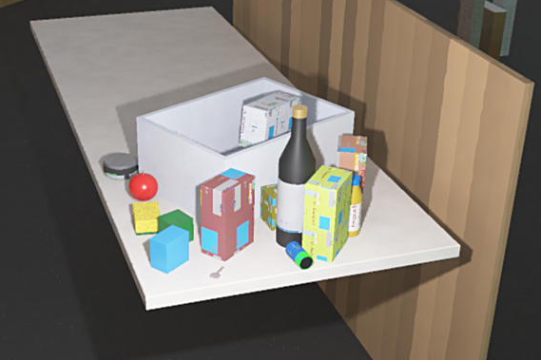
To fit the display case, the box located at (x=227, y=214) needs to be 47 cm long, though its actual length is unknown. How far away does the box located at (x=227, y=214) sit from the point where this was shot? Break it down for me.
Actual size ≈ 18.3 cm
Opposite edges: (227, 169), (227, 259)
Size in the image = 259 - 169 = 90 px
Focal length ≈ 930 px
Depth = focal length × actual size / size in the image = 930 × 18.3 / 90 = 189.1 cm
